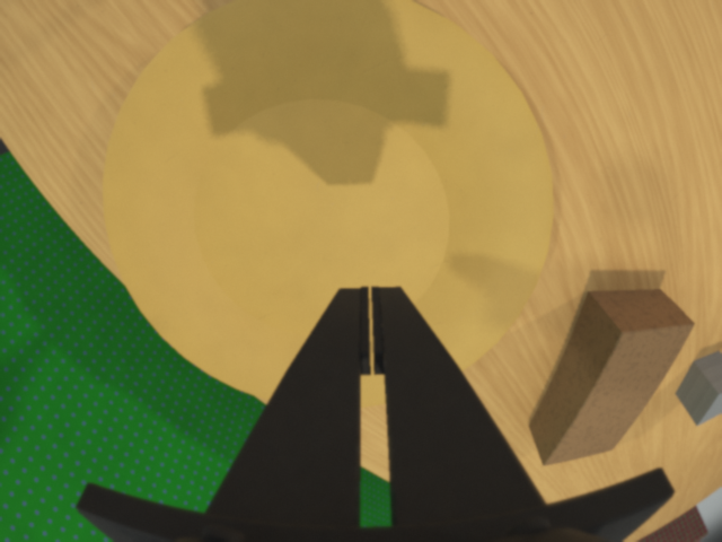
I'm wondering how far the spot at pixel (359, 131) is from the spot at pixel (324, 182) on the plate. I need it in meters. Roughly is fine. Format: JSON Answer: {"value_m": 0.03}
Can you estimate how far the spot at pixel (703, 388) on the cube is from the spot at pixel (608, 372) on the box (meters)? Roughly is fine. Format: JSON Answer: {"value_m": 0.18}
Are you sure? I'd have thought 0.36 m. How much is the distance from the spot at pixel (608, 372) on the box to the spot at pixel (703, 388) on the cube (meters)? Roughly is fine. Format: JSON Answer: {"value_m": 0.18}
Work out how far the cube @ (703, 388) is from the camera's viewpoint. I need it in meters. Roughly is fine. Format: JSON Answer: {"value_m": 0.2}
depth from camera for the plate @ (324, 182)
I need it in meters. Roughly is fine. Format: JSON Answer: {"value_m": 0.15}
